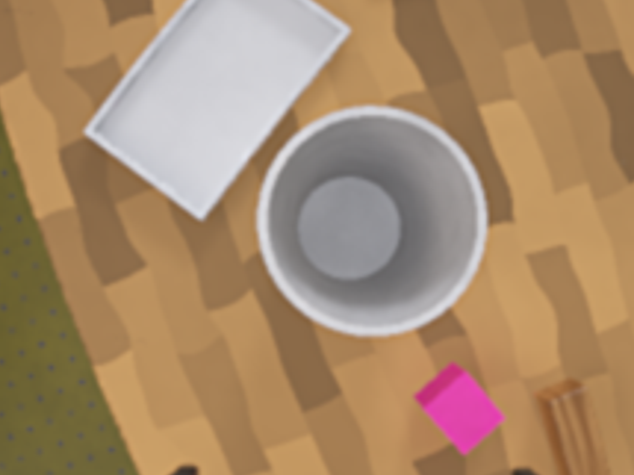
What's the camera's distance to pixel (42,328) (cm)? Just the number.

110.2

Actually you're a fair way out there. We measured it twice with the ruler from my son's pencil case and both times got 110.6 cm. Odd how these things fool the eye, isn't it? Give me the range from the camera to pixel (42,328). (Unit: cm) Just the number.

110.6

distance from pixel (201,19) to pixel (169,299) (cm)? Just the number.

14.5

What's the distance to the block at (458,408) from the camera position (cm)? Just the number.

31.9

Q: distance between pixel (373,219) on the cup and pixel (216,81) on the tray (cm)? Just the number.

10.6

